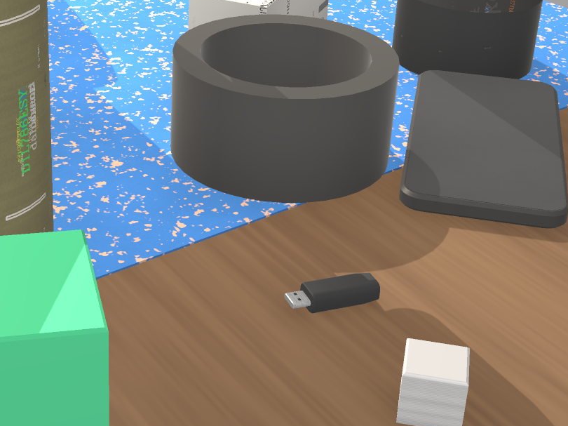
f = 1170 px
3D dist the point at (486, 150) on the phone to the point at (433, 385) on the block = 19 centimeters.
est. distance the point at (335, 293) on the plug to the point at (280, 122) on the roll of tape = 9 centimeters.
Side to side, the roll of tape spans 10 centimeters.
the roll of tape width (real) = 10 centimeters.
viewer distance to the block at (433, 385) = 38 centimeters.
